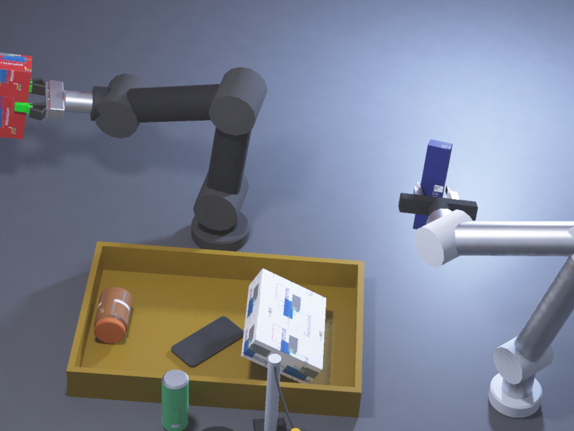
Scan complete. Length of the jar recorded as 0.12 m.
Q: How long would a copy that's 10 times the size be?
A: 1.2 m
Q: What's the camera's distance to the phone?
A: ~3.15 m
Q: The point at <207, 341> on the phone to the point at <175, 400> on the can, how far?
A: ~0.27 m
